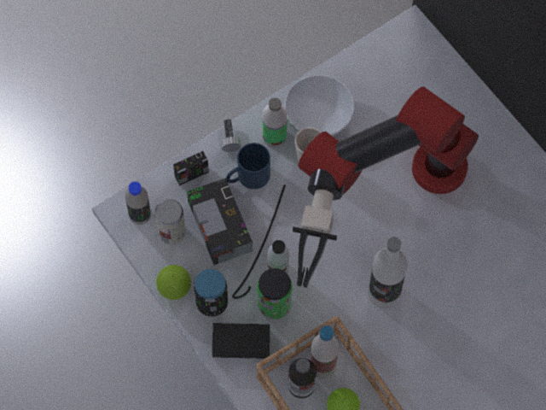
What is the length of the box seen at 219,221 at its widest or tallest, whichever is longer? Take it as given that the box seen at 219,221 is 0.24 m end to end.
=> 0.24 m
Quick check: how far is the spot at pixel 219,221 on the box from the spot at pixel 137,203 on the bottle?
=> 0.26 m
